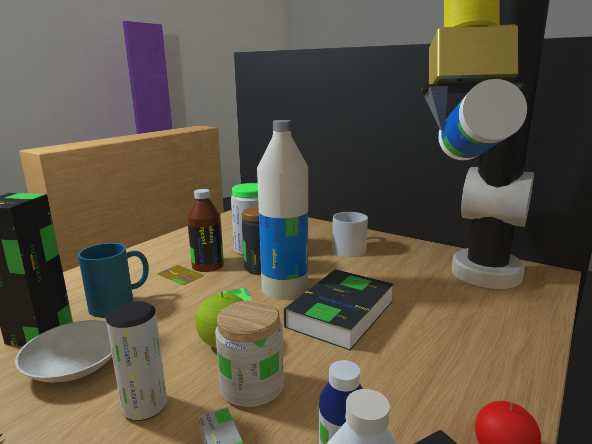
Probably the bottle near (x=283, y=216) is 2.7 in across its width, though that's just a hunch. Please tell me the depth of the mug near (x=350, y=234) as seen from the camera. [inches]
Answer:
Roughly 37.3 in
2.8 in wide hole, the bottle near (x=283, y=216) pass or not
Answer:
No
